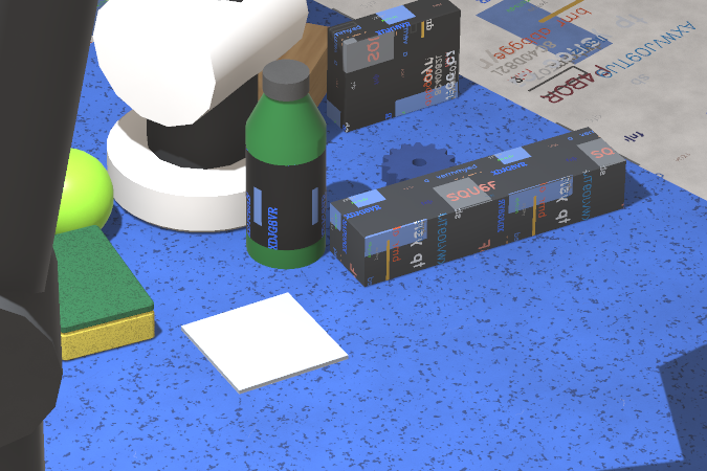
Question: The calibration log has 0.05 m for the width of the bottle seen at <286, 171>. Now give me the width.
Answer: 0.05 m

